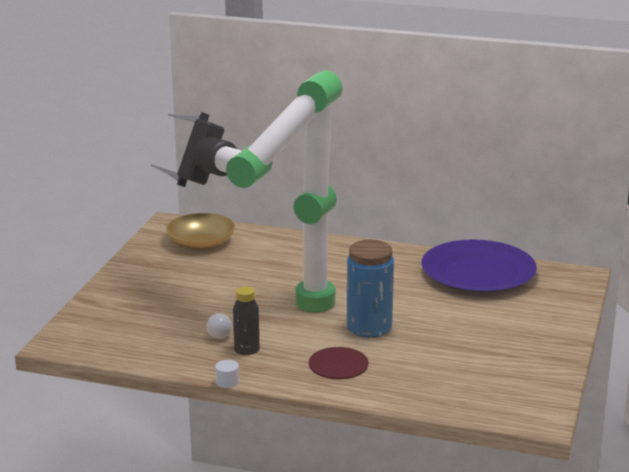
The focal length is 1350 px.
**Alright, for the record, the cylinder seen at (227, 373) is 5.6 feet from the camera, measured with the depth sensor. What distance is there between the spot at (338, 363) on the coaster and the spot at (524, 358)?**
0.8 feet

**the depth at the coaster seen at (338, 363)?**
5.8 feet

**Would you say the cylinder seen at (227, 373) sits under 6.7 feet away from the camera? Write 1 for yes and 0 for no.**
1

